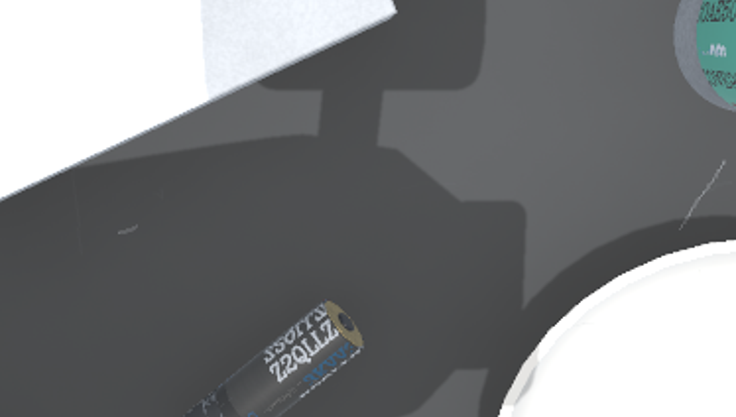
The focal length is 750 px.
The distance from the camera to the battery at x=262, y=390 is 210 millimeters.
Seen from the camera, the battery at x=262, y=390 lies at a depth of 210 millimeters.
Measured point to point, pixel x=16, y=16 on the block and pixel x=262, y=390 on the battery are 118 millimeters apart.
